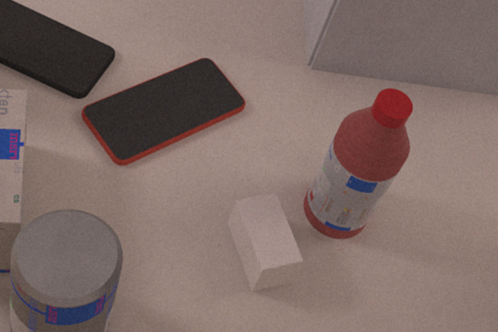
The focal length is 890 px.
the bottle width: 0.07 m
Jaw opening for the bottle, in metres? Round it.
0.07 m
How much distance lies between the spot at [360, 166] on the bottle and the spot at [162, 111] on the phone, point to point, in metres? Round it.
~0.25 m
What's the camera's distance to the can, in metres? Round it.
~0.7 m
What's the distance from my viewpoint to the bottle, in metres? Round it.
~0.84 m
